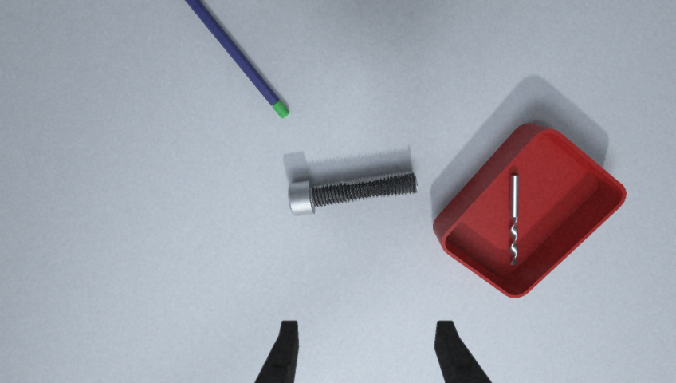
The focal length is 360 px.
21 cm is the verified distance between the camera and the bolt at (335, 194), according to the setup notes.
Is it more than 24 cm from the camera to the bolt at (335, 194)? Nope.
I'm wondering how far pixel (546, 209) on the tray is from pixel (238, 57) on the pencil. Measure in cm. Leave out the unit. 20
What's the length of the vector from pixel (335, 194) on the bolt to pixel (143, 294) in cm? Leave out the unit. 16
